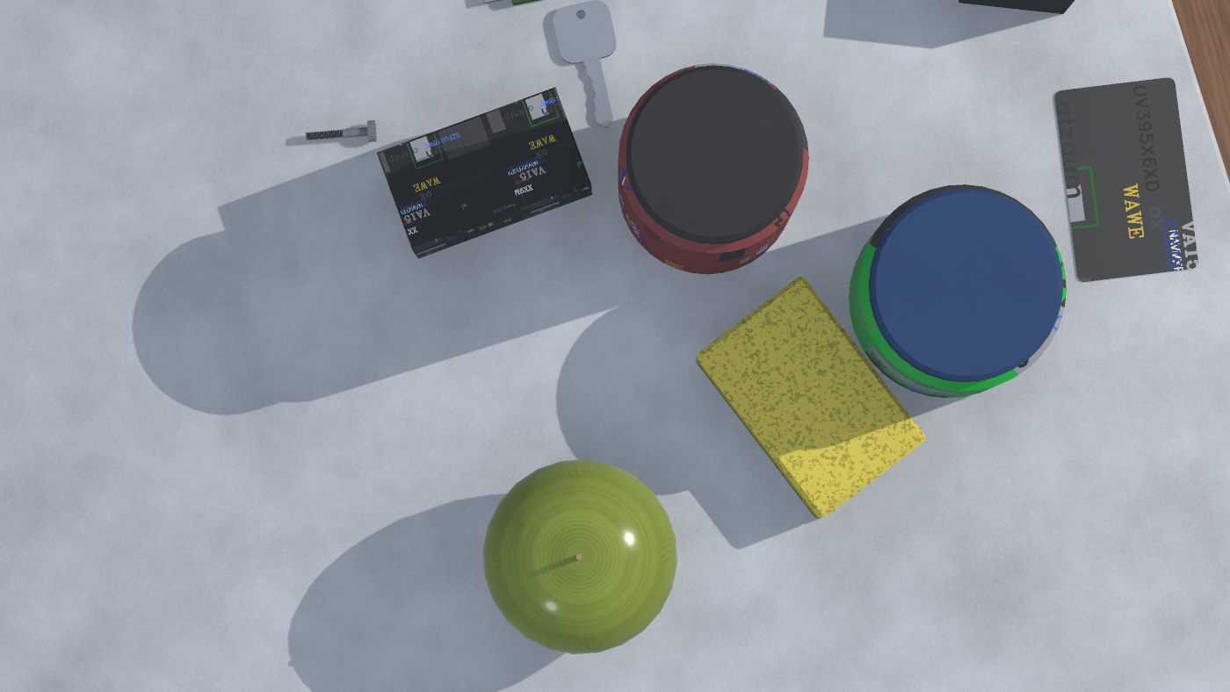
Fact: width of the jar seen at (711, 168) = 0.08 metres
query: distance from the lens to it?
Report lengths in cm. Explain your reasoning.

True span = 8.0 cm (given)
Edges: (619, 165), (808, 171)
Span in pixels = √((808 - 619)² + (171 - 165)²) = 189 px
Focal length ≈ 3810 px
Depth = focal length × true span / span in pixels = 3810 × 8.0 / 189 = 161.3 cm
